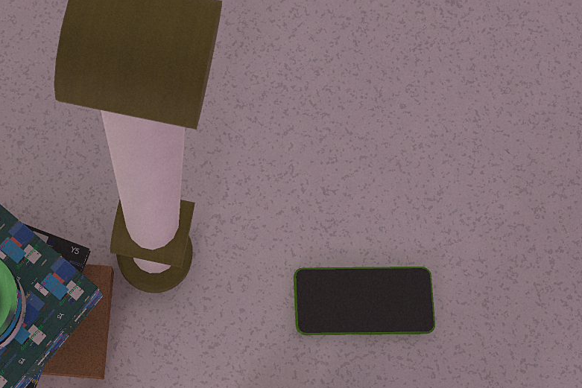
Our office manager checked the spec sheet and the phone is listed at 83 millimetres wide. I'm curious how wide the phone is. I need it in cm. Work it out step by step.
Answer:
Actual size = 8.3 cm, as given
There's nothing to calculate: the width is 8.3 cm.
